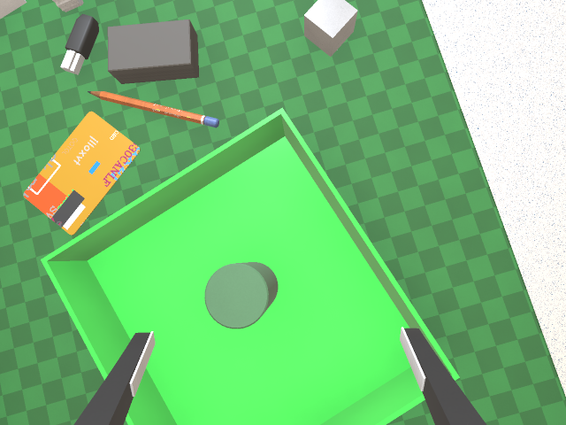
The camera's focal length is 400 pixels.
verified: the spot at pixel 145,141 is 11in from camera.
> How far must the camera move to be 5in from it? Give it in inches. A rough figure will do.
That would be 6in.
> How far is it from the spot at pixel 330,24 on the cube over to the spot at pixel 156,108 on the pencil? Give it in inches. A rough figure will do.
I get 5in.
